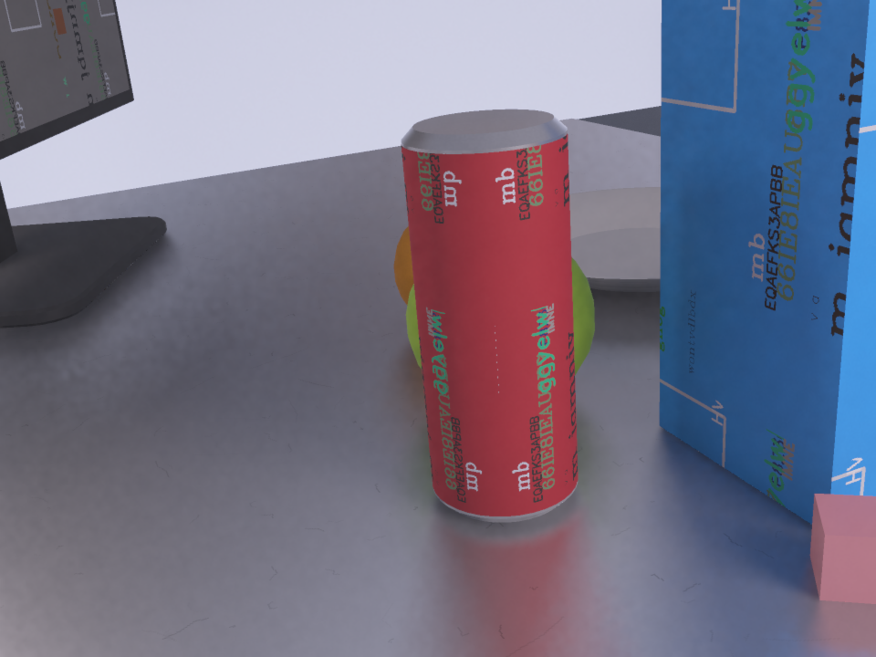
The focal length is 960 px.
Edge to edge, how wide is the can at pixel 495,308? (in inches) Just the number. 2
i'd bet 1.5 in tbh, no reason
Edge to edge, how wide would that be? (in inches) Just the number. 2
